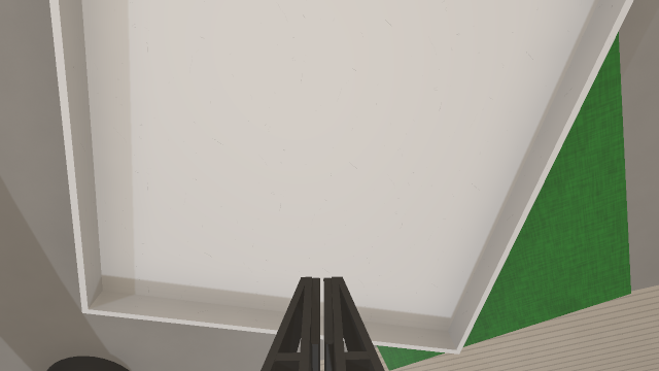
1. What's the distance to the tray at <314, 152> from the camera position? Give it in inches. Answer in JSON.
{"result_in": 9.8}
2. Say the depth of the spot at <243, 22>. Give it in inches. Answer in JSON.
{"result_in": 8.3}
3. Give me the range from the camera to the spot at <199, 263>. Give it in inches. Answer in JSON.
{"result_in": 11.1}
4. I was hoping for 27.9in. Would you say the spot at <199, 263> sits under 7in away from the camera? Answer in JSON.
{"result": false}
